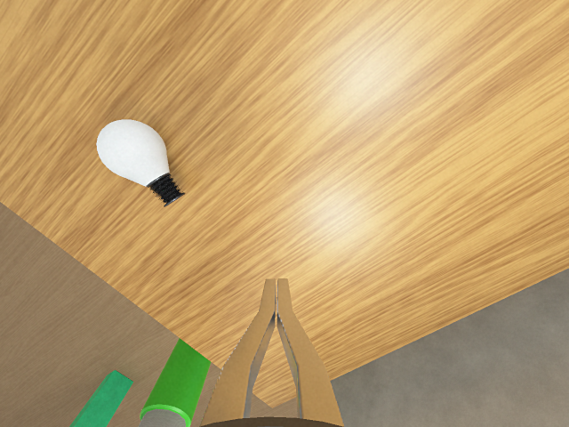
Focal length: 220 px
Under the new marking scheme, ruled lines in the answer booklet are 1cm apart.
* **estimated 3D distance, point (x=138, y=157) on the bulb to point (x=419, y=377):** 52cm
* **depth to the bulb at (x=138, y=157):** 19cm
